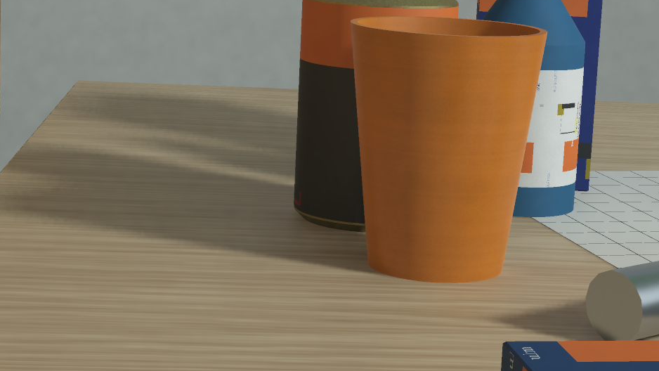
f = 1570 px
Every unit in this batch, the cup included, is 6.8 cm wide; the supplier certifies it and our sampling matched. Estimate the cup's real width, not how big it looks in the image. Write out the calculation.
Physical size ~ 6.8 cm (as stated)
So the width is 6.8 cm.
